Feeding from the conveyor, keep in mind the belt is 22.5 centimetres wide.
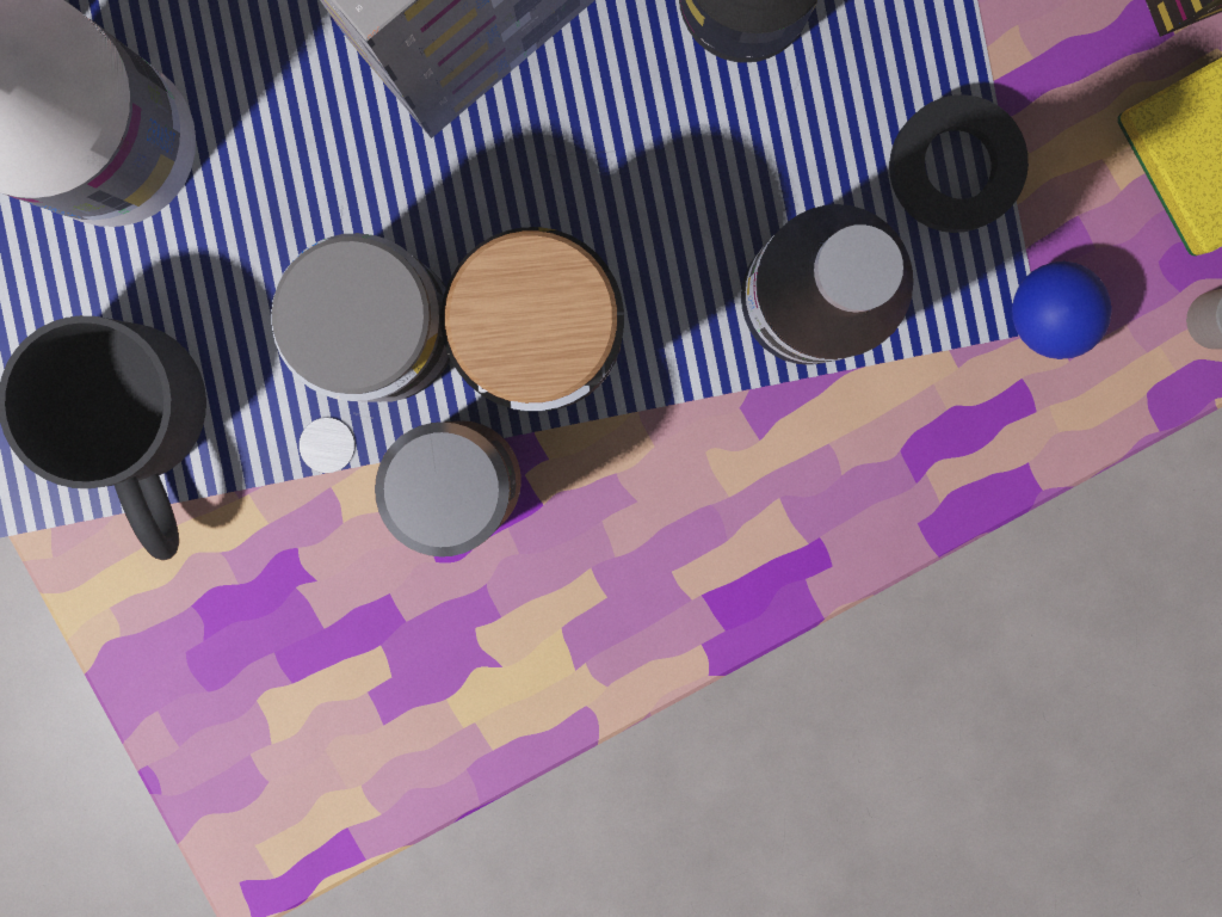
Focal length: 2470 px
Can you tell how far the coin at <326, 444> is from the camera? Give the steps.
Actual size ≈ 2.4 cm
Endpoints: (300, 445), (353, 445)
Size in the image = 353 − 300 = 53 px
Depth = focal length × actual size ÷ size in the image = 2470 × 2.4 ÷ 53 = 111.8 cm
